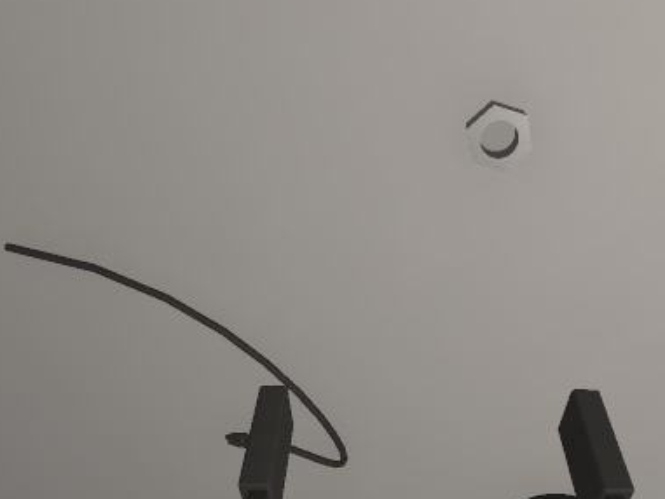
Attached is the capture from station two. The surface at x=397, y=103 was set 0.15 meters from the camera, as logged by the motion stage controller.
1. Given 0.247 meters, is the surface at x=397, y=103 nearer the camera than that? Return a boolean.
True
